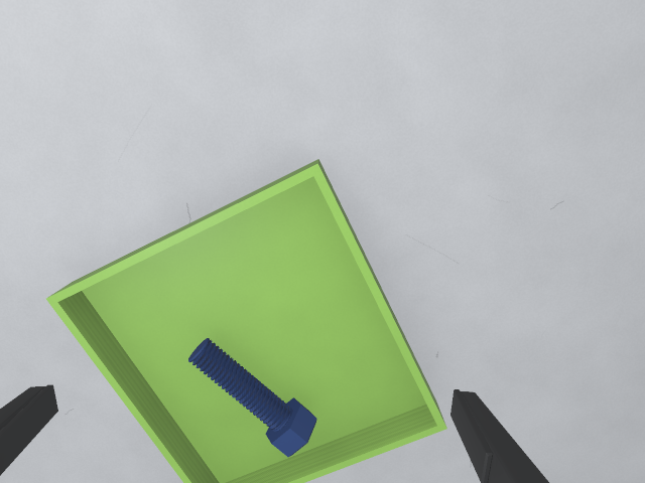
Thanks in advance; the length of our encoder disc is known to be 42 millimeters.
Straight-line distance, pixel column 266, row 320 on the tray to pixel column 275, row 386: 32 millimeters.
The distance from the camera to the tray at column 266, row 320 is 168 millimeters.
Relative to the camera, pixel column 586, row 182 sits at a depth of 153 millimeters.
